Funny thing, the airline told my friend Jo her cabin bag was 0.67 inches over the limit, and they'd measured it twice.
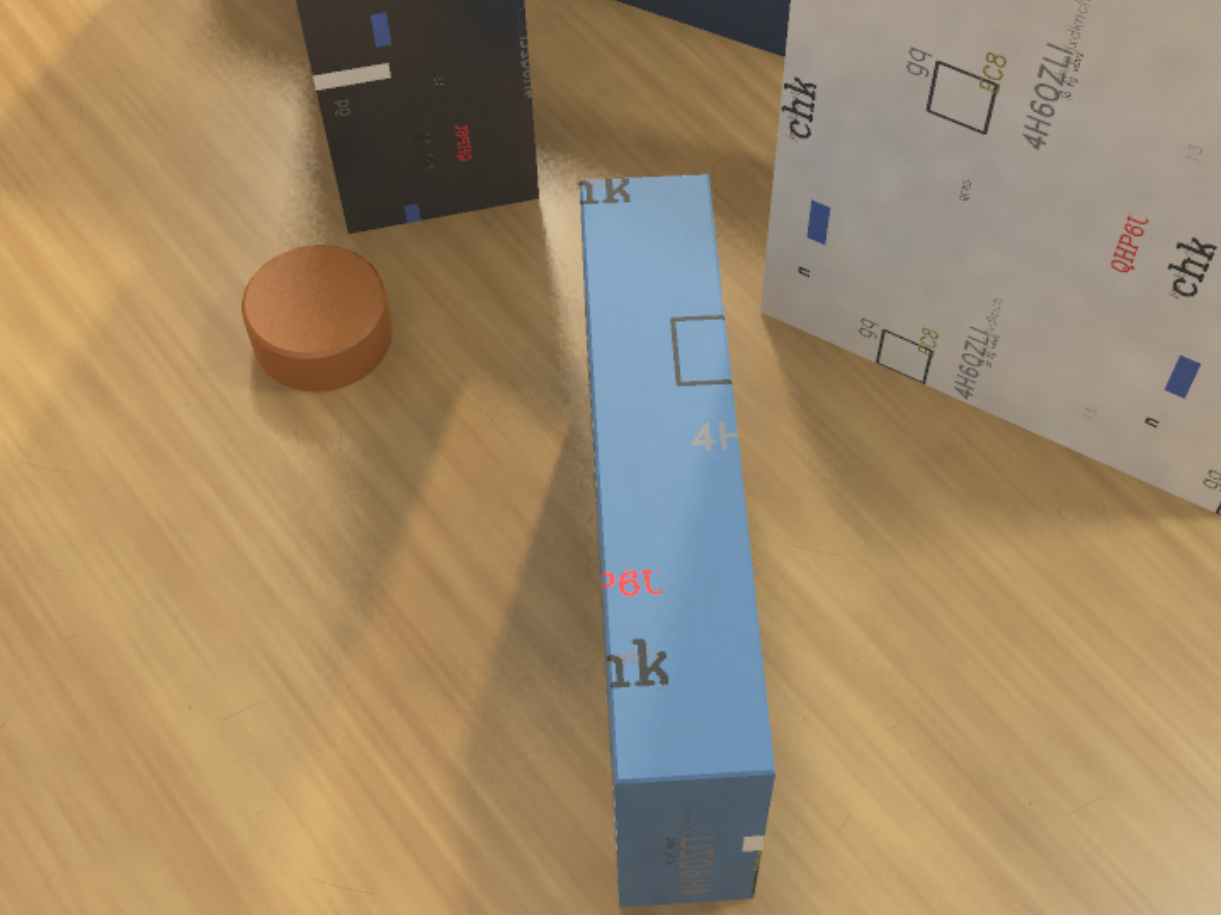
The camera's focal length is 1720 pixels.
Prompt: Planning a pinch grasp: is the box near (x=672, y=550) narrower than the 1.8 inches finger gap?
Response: Yep.

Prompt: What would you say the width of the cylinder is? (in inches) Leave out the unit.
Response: 1.7

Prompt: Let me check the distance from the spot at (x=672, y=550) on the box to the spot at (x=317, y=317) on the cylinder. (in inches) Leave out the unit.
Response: 6.8

